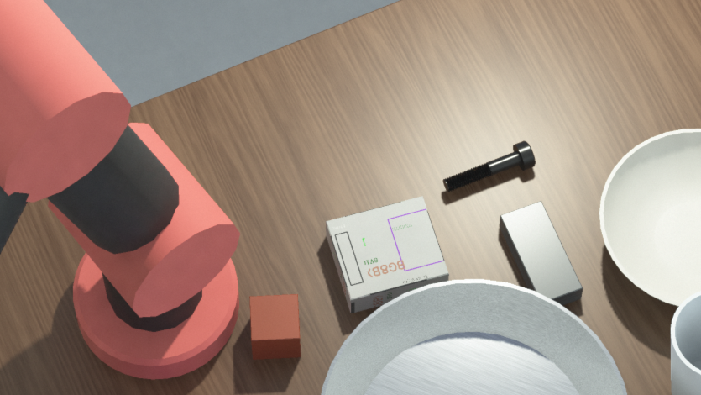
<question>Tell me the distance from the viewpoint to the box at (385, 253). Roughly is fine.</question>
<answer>2.2m from the camera.</answer>
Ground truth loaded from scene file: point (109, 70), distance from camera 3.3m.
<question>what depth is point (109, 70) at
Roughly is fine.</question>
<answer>Based on your figure, 3.3m.</answer>
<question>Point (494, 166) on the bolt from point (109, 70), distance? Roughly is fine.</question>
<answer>I get 1.2m.</answer>
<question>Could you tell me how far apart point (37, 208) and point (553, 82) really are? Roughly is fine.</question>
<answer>I get 0.4m.</answer>
